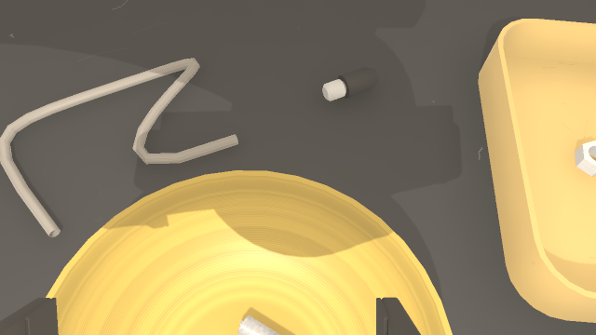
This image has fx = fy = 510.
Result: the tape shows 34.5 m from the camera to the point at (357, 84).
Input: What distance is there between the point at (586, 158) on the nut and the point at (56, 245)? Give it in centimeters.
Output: 32.6 cm
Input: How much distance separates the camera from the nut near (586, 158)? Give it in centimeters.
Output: 32.4 cm
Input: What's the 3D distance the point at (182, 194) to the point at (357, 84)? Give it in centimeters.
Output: 14.8 cm
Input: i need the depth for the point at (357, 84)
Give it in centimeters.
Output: It looks closer to 34.5 cm, so I'd double-check that 34.5 m.
